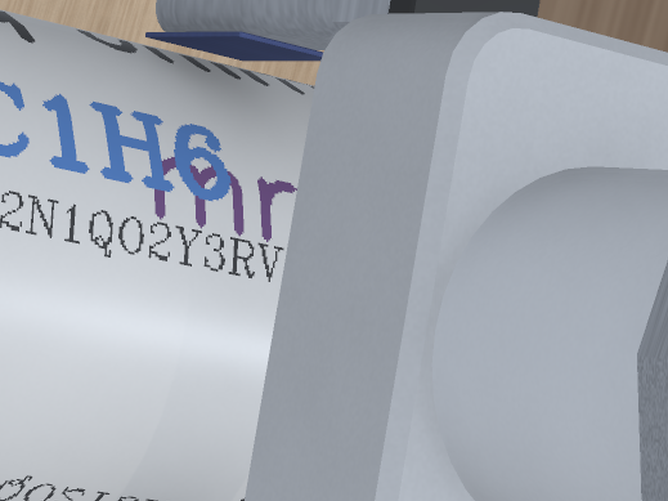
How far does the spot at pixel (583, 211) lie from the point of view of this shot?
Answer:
16 inches
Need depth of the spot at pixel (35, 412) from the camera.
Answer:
19 inches
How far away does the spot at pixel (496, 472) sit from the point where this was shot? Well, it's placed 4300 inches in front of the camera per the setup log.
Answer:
I think there's been a mix-up: it looks like 16 inches, not 4300 inches.
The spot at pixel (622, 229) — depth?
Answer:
16 inches
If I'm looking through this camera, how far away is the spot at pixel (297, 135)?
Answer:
21 inches
